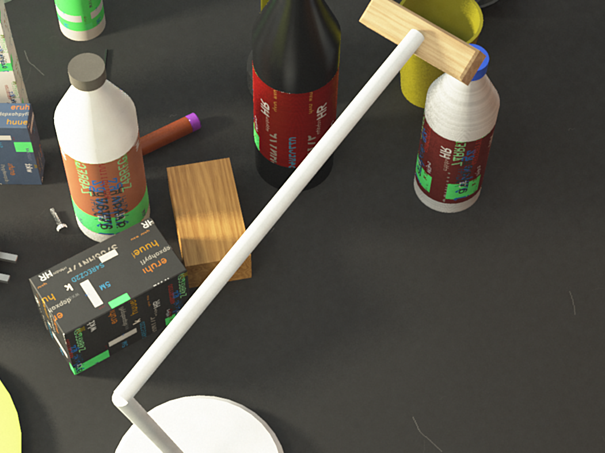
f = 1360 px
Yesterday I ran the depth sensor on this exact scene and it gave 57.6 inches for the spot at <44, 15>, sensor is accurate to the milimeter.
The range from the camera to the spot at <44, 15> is 57.6 inches.
